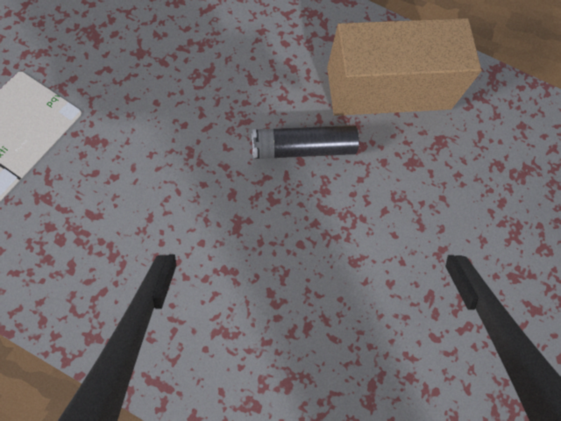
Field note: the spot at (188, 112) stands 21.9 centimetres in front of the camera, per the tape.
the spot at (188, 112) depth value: 21.9 centimetres
